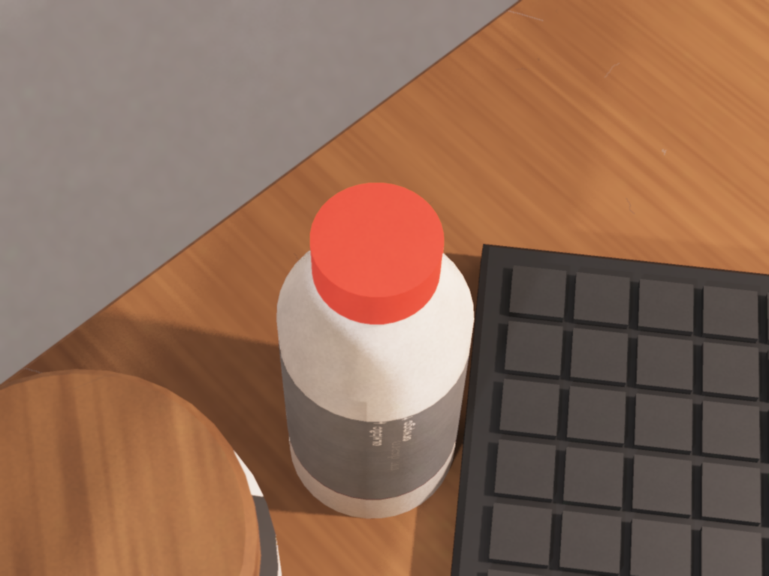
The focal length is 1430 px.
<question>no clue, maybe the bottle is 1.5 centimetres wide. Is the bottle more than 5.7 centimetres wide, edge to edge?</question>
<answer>no</answer>
